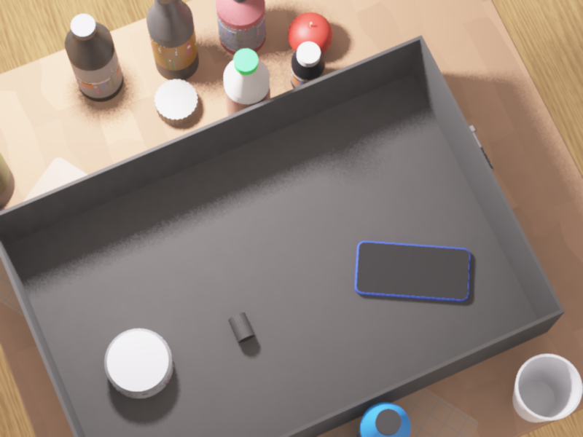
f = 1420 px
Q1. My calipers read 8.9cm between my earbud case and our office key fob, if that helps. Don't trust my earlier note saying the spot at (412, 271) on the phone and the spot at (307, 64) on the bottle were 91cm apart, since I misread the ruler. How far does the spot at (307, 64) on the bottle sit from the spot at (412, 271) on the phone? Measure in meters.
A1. From the spot at (412, 271) on the phone to the spot at (307, 64) on the bottle it is 0.3 m.

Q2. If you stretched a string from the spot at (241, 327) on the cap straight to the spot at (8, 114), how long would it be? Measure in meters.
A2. The segment joining the spot at (241, 327) on the cap and the spot at (8, 114) has a length of 0.44 m.

